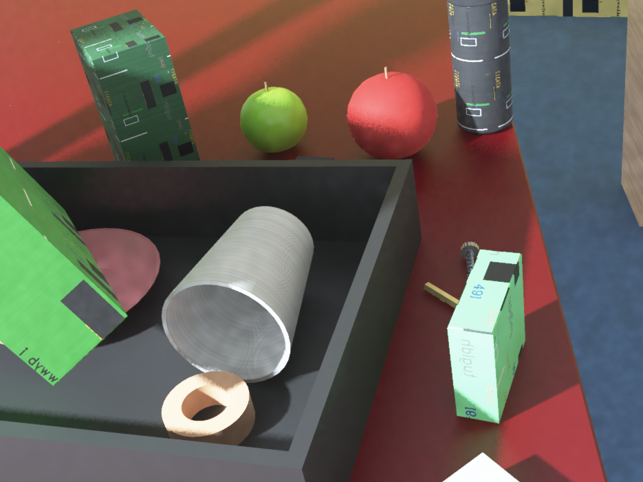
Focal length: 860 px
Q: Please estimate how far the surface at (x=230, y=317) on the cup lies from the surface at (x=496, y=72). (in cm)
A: ~34.3 cm
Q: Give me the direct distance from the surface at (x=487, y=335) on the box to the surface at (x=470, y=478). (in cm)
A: It comes to 8 cm.
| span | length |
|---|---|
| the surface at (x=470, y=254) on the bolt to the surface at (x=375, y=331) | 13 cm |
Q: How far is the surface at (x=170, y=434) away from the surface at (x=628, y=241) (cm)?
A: 164.1 cm
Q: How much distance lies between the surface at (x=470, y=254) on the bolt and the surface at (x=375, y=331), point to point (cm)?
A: 13 cm, as you mentioned.
